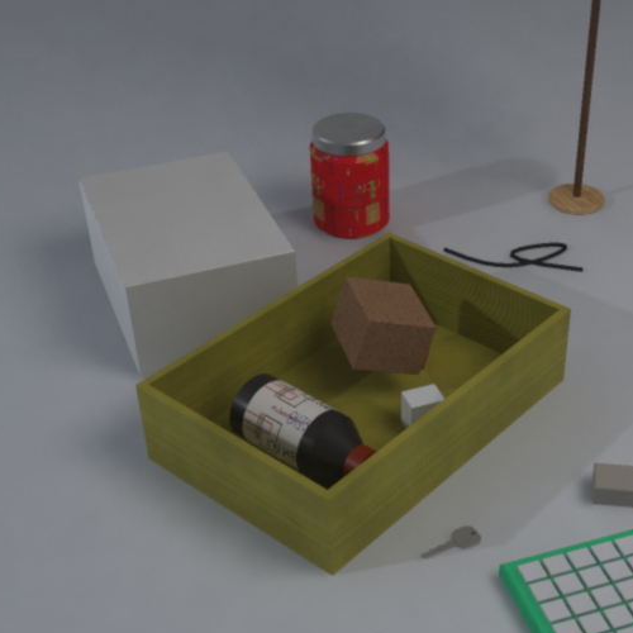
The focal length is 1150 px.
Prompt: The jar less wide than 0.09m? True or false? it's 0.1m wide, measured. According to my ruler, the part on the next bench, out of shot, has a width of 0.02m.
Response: False.

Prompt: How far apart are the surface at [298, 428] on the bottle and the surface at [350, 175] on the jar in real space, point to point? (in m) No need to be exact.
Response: 0.48m.

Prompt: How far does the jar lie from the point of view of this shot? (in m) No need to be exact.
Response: 1.5m.

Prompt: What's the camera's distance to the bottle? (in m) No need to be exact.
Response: 1.14m.

